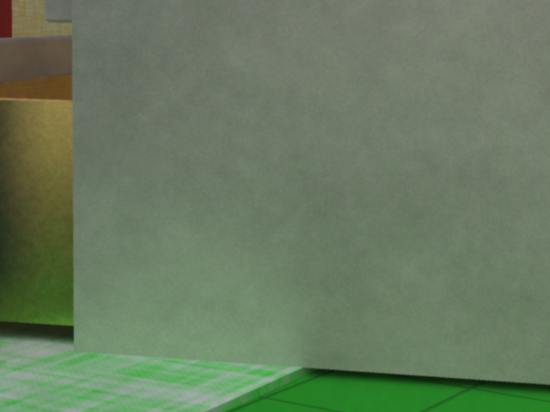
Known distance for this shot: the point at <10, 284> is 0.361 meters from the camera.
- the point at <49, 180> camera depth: 0.355 meters.
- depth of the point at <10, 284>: 0.361 meters.
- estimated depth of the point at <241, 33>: 0.331 meters.
